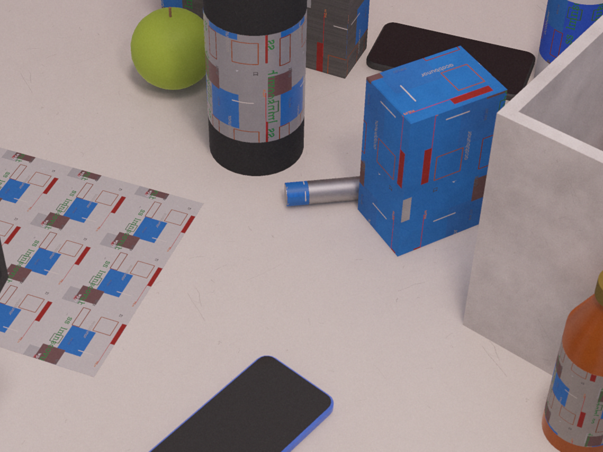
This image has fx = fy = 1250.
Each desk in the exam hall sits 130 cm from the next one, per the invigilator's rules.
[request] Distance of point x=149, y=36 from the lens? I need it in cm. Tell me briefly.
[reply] Point x=149, y=36 is at a depth of 117.5 cm.
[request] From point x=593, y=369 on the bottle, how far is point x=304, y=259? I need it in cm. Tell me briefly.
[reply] The straight-line distance between point x=593, y=369 on the bottle and point x=304, y=259 is 29.5 cm.
